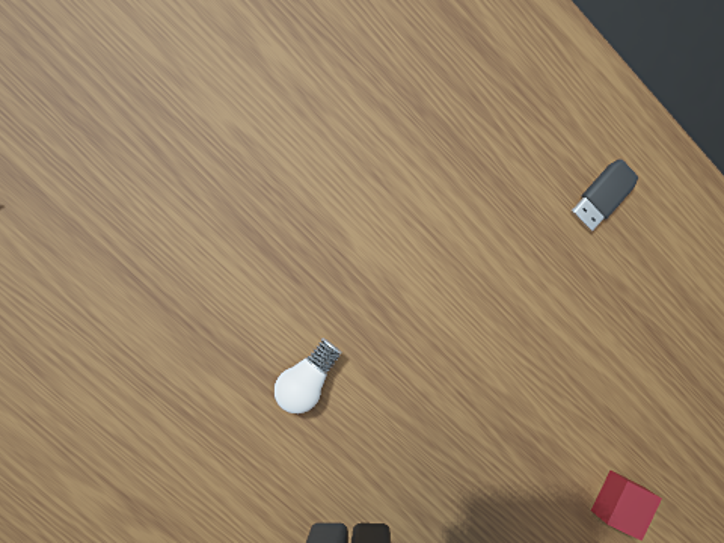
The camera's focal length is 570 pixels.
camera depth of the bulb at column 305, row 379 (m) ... 0.289
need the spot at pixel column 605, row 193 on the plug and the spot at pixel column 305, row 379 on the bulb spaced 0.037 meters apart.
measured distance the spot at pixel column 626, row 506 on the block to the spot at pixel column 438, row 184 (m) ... 0.212
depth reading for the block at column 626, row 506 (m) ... 0.315
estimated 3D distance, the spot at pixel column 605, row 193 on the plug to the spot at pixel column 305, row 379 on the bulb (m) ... 0.198
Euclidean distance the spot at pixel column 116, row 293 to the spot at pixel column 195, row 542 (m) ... 0.137
